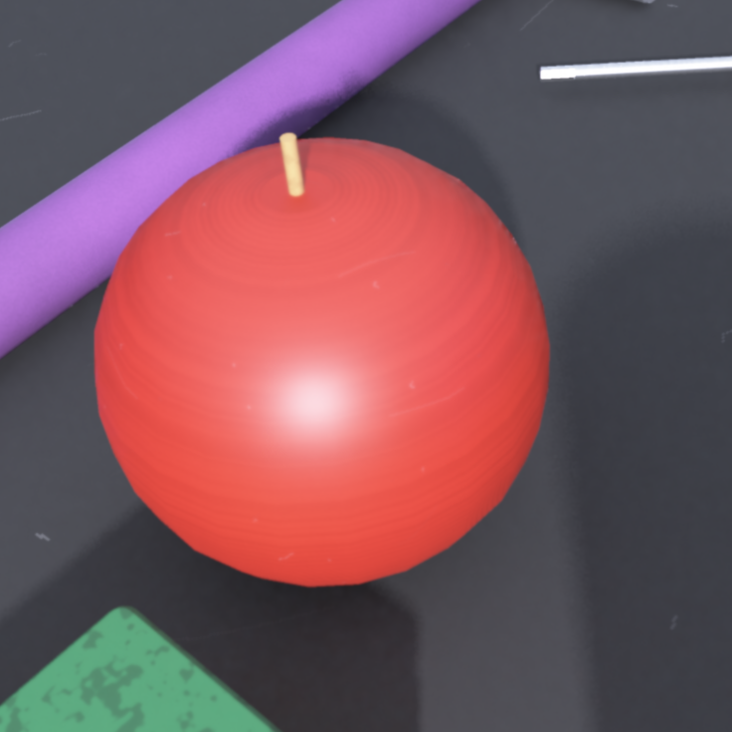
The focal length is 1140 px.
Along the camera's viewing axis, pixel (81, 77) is 14.7 inches out.
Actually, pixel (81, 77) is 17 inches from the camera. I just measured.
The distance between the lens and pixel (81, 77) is 17 inches.
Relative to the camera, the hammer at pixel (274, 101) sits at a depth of 14.2 inches.
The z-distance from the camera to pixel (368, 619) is 9.8 inches.
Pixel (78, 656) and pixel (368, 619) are 2.7 inches apart.
